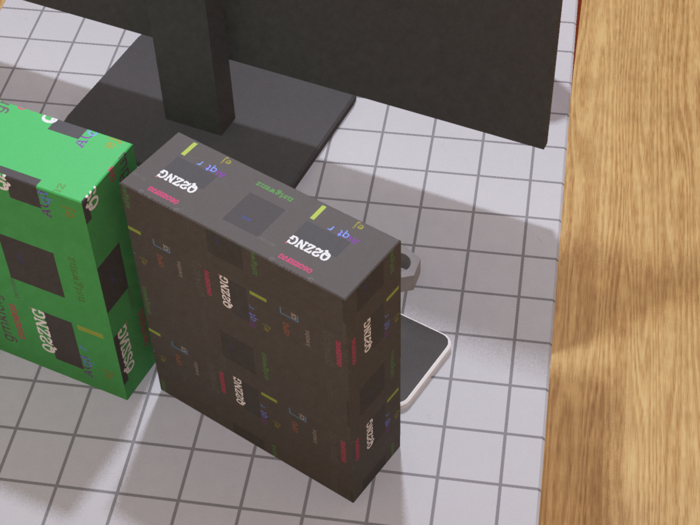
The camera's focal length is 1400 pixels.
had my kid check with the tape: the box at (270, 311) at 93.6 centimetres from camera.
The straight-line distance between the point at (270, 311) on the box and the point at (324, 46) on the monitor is 35.2 centimetres.
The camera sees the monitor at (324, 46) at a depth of 120.9 centimetres.
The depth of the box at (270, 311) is 93.6 centimetres.
